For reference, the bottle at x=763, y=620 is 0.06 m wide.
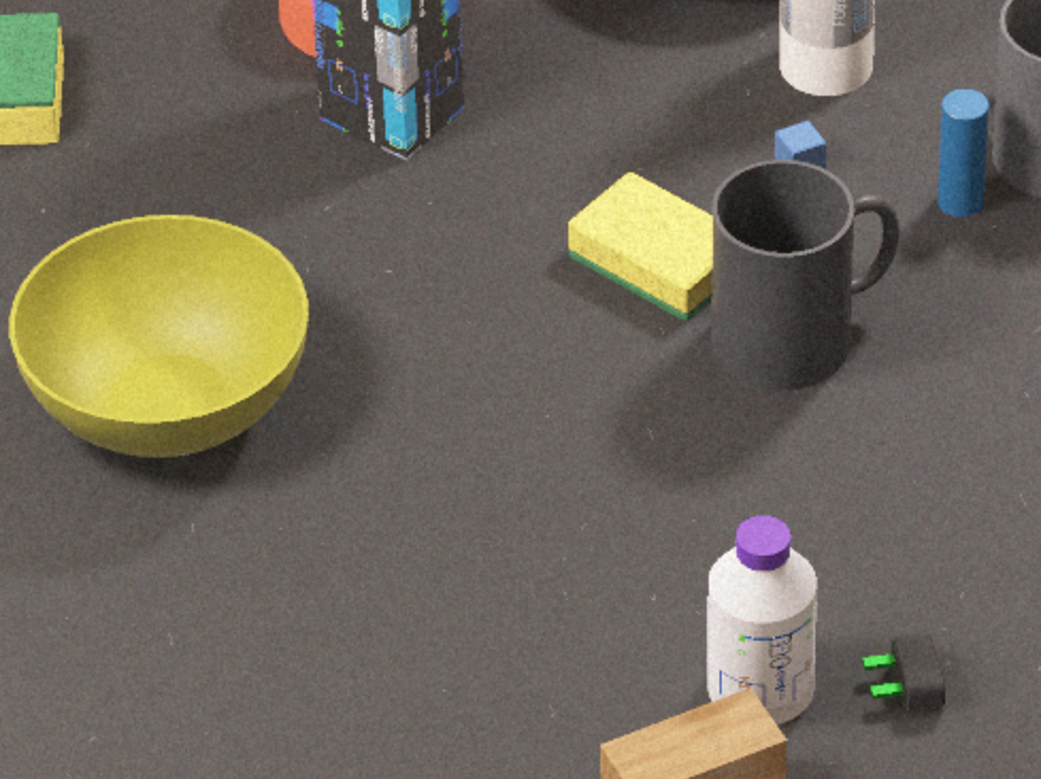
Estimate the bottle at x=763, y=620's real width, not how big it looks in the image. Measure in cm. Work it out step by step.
True span = 6.0 cm (from the question)
So the width is 6.0 cm.
